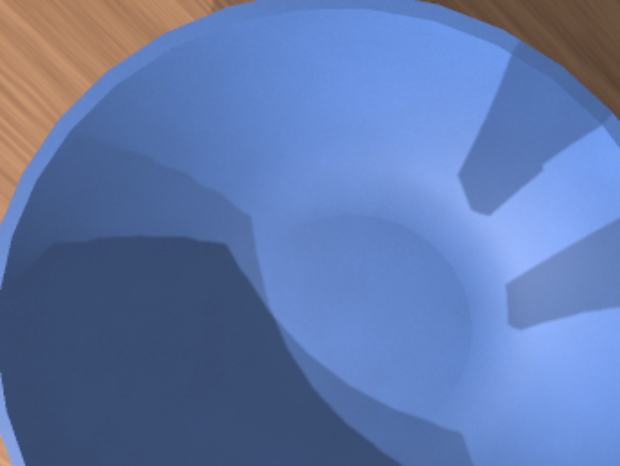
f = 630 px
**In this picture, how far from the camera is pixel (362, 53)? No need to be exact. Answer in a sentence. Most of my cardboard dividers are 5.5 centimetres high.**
In camera coordinates, pixel (362, 53) has a depth of 14 centimetres.

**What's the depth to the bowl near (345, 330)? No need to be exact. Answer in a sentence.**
The distance between the lens and the bowl near (345, 330) is 17 centimetres.

